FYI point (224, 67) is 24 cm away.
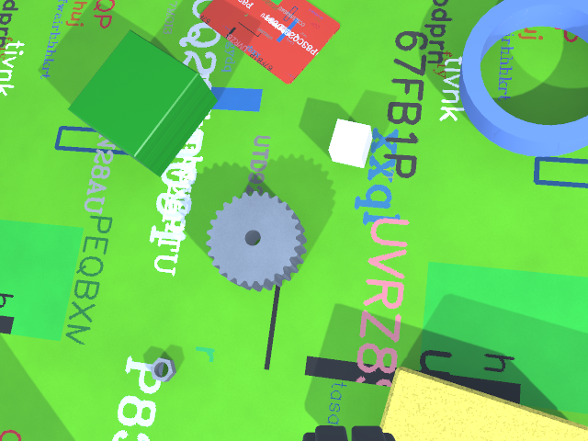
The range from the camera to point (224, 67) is 24 cm.
